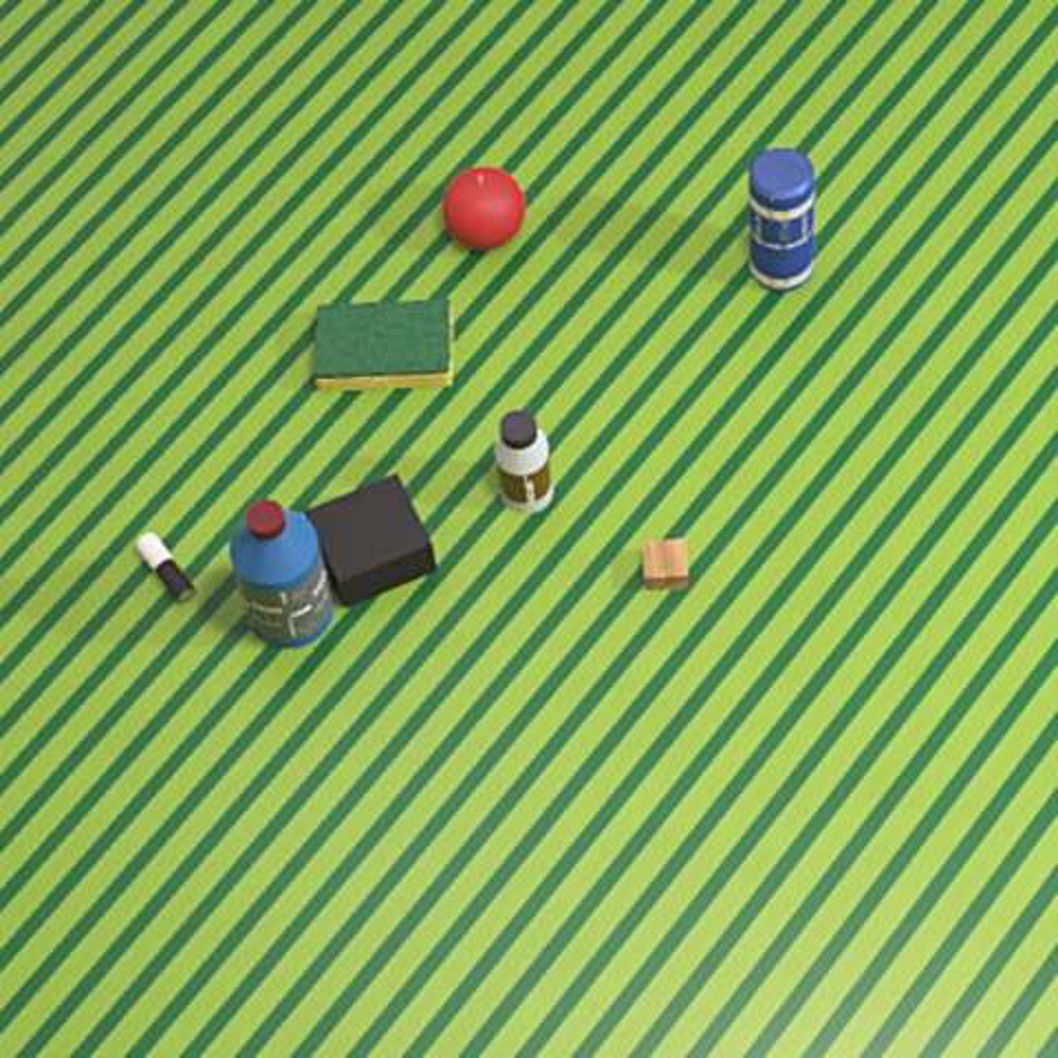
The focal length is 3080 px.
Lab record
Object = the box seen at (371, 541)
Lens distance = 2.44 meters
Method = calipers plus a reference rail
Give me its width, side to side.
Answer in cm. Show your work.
Depth = 244.0 cm, as given
Endpoints: (324, 560), (420, 520)
Apparent size = √((420 - 324)² + (560 - 520)²) = 104 px
Real size = depth × apparent size / focal length = 244.0 × 104 / 3080 = 8.2 cm
